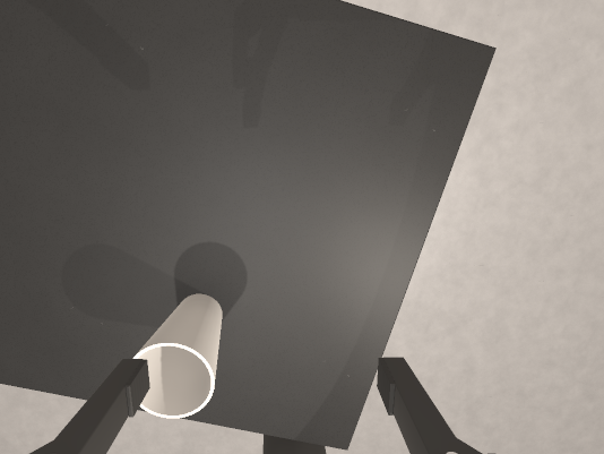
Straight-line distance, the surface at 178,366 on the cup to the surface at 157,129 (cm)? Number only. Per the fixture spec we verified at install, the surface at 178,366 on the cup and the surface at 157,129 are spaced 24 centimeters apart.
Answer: 24
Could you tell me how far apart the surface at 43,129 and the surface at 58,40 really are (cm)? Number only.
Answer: 8.6
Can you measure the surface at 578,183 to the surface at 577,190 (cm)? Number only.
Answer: 2.3
